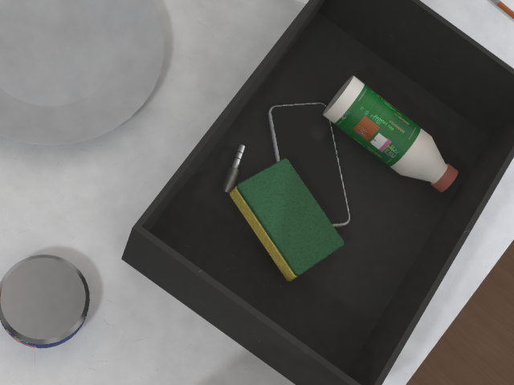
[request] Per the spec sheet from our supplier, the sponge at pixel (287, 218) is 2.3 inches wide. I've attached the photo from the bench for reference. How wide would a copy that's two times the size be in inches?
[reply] 4.6
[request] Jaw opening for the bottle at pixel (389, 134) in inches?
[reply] 1.6
